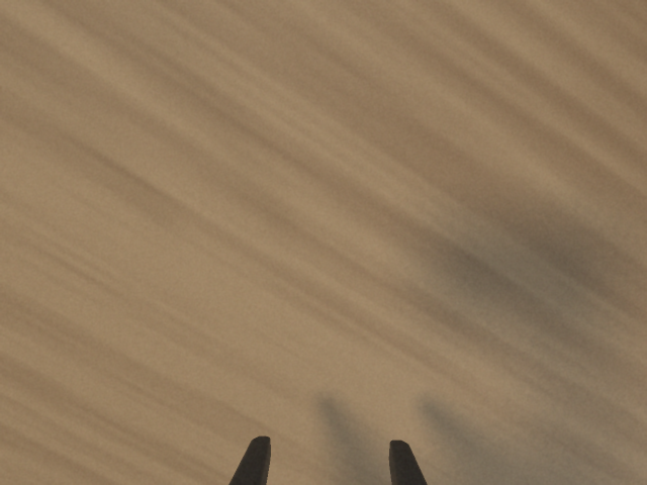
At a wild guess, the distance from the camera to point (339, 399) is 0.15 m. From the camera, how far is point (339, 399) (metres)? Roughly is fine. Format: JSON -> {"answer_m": 0.13}
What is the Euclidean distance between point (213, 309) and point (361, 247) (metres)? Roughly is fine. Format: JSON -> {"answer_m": 0.04}
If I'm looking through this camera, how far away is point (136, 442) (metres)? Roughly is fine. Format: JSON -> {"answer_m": 0.14}
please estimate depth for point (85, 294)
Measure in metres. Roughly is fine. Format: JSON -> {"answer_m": 0.13}
